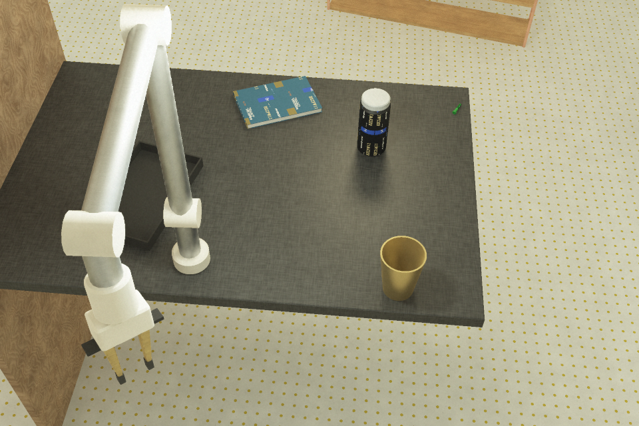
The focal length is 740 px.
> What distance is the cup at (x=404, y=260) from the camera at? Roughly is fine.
1.4 m
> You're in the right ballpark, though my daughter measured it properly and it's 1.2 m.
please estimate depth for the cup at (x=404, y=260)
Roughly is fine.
1.2 m
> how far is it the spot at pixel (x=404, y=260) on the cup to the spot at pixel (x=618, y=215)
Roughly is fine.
1.2 m
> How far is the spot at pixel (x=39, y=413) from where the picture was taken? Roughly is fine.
1.6 m
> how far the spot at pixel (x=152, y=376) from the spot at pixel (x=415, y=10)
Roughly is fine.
1.7 m
